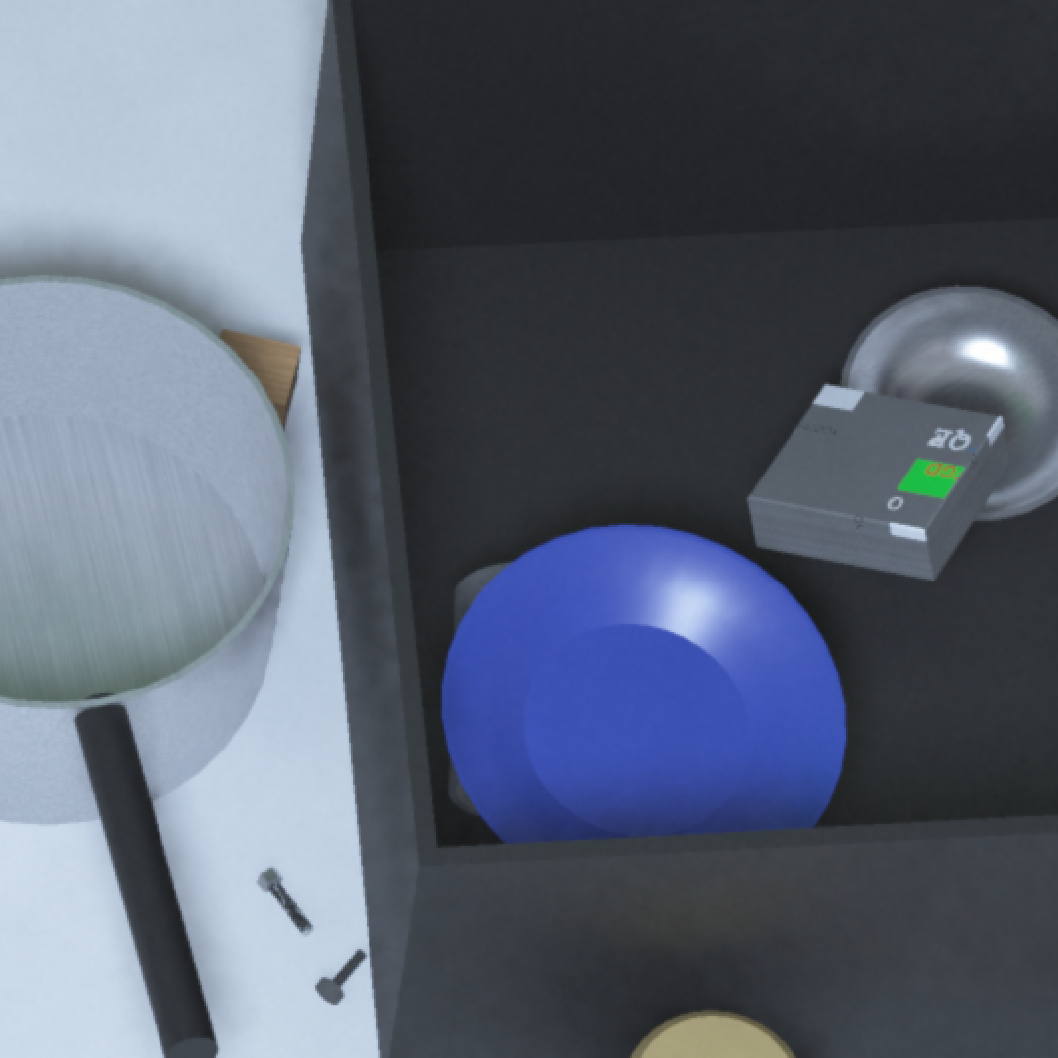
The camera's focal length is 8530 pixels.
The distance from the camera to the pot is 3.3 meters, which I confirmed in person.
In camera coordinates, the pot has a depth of 3.3 meters.
